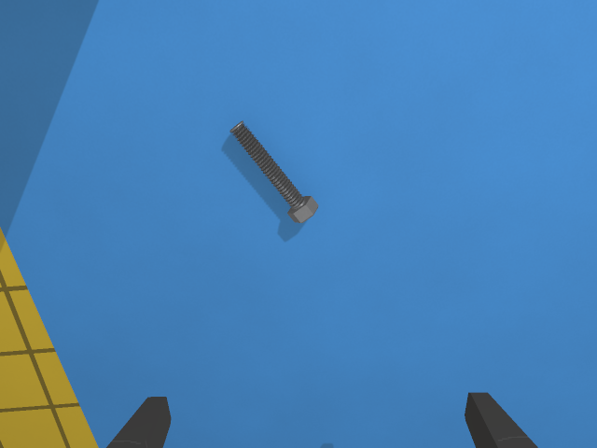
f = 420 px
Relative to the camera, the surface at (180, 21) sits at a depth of 131 millimeters.
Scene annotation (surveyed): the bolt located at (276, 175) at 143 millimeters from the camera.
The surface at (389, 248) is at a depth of 163 millimeters.
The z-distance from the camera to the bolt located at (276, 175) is 143 millimeters.
